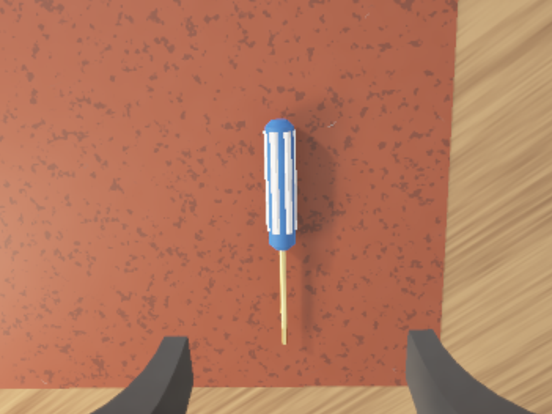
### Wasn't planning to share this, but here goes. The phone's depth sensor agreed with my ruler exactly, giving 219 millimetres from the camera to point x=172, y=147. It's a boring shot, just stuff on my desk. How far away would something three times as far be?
657 millimetres.

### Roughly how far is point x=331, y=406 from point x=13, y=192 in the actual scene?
212 millimetres.

